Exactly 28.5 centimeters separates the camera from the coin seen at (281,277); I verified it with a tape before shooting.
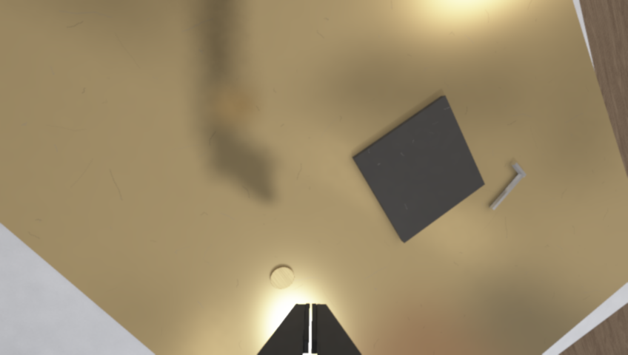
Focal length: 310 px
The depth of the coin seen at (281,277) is 28.5 centimeters.
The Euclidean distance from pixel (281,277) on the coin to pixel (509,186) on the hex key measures 25.3 centimeters.
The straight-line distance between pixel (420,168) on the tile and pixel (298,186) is 11.6 centimeters.
